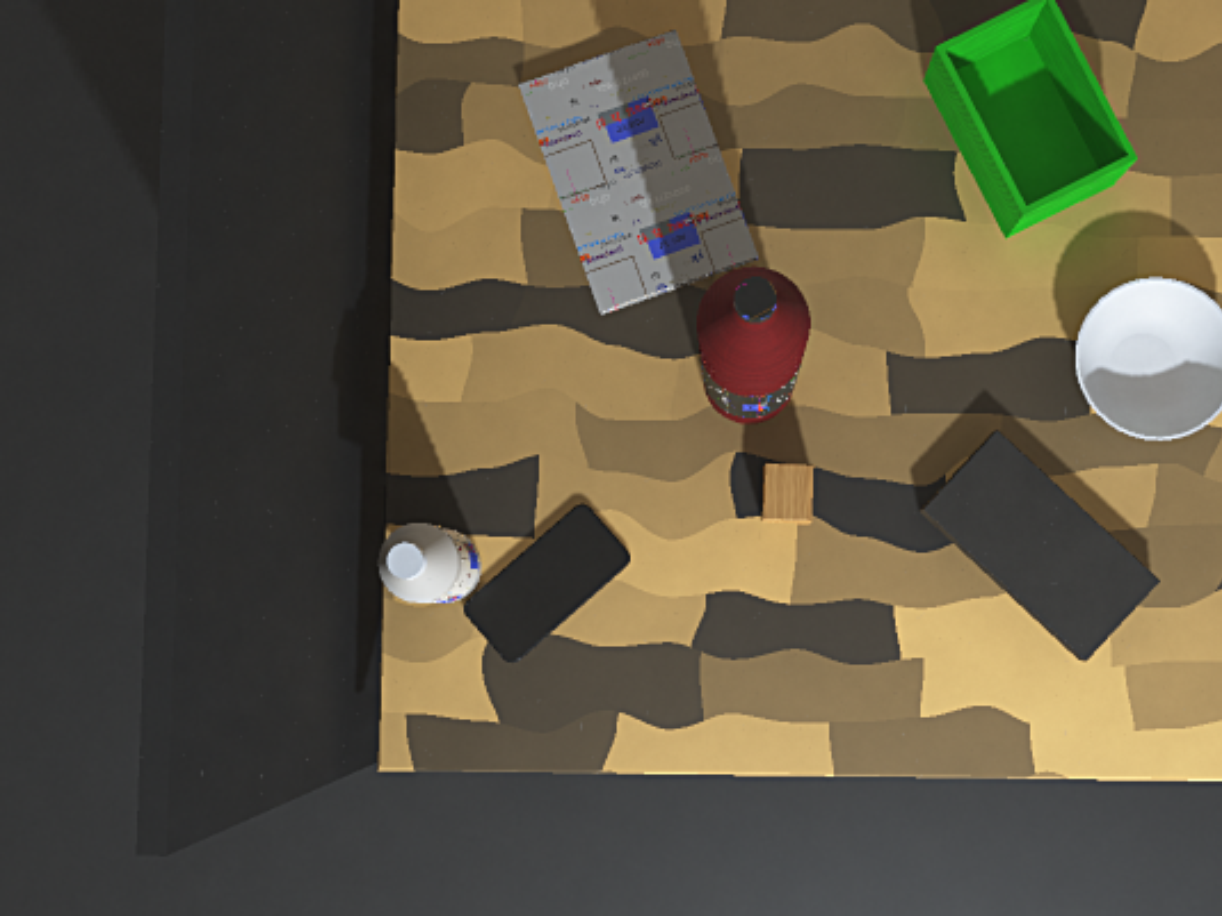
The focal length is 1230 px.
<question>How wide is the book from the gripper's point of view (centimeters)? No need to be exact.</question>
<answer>Approximately 16 cm.</answer>
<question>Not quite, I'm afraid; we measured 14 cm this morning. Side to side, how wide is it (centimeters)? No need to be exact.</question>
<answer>14 cm.</answer>
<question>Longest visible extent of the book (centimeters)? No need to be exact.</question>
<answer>Approximately 21 cm.</answer>
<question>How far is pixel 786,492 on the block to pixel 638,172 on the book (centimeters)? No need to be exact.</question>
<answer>Approximately 30 cm.</answer>
